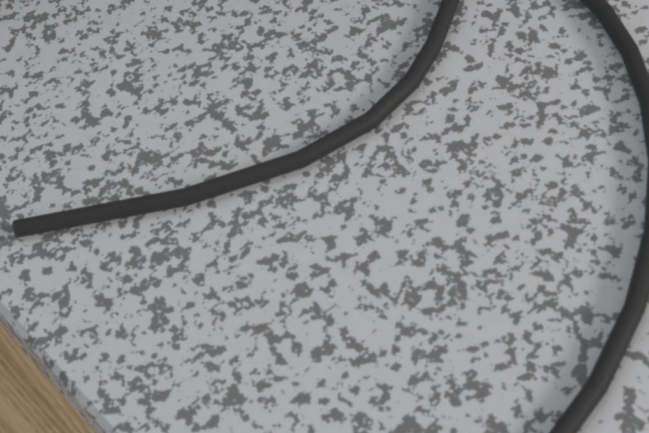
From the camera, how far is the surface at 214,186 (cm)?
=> 36.6cm
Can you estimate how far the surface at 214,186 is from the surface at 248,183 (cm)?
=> 0.9cm
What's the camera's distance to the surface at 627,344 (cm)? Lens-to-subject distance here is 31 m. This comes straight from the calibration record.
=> About 31.2cm, going by the photo. Is 31 m a typo?
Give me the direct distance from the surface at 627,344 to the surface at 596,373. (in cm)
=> 1.2cm
